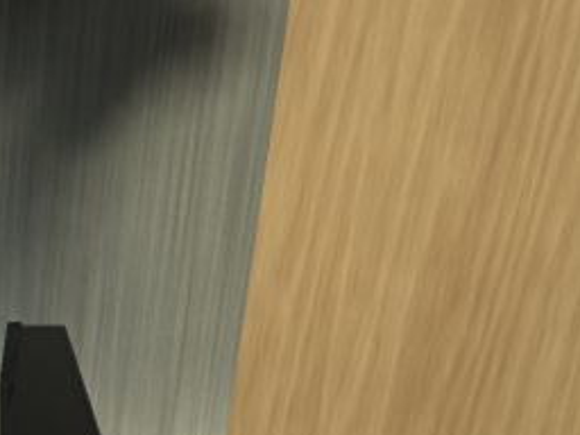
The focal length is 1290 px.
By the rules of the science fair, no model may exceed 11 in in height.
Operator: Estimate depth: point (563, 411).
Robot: 9.6 in, roughly.
